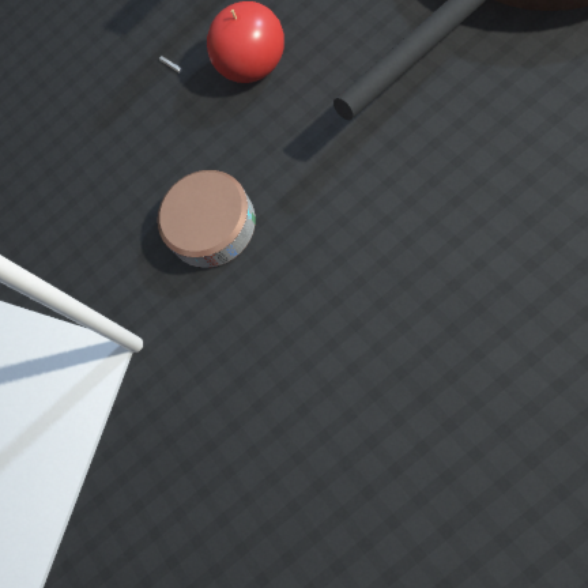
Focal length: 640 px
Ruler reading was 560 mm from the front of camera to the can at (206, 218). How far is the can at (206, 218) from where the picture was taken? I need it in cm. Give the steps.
Distance from the camera = 56.0 cm (as stated)
So the depth is 56.0 cm.
